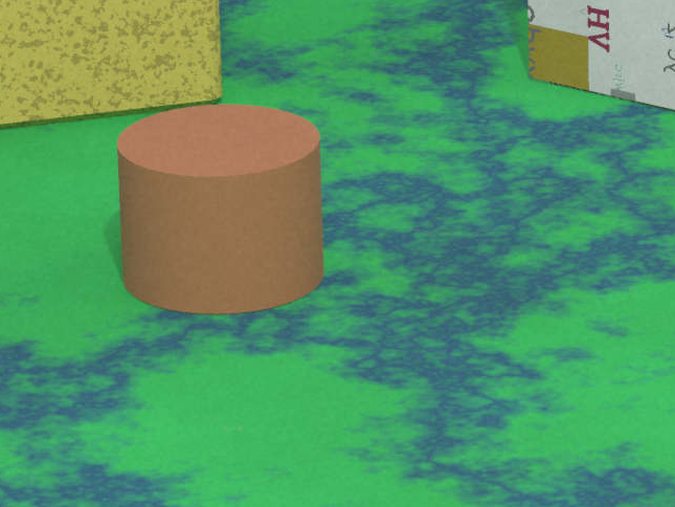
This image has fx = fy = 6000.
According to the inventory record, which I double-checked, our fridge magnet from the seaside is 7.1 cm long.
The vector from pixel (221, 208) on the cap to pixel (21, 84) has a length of 11 cm.
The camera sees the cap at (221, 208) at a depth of 111.8 cm.
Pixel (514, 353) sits 110.5 cm from the camera.
